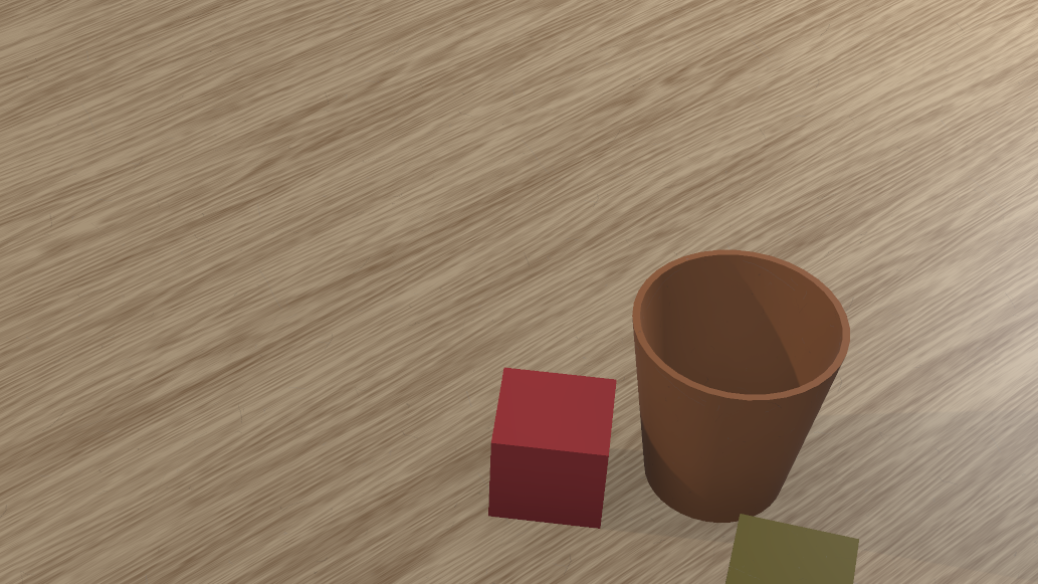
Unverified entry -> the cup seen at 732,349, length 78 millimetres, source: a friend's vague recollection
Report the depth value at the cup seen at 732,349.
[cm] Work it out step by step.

Real size ≈ 11.0 cm
Opposite edges: (658, 495), (774, 257)
Size in pixels = sqrt((774 - 658)^2 + (495 - 257)^2) = 265 px
Focal length ≈ 1650 px
Depth = focal length * real size / size in pixels = 1650 * 11.0 / 265 = 68.5 cm
